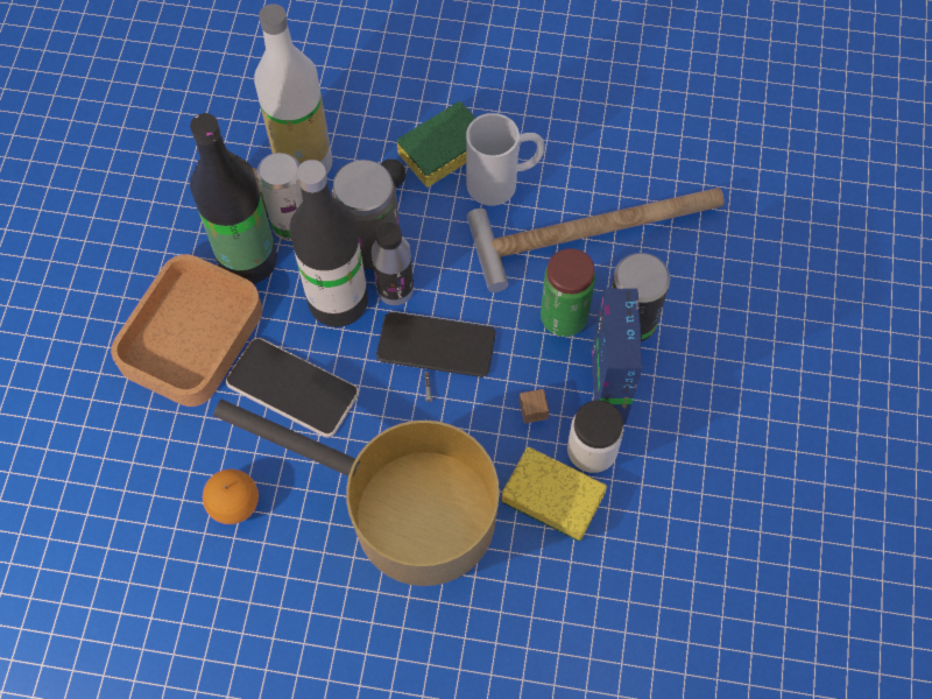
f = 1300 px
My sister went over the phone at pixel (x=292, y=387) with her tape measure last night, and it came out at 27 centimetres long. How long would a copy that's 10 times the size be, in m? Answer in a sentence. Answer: That comes to 2.7 m.
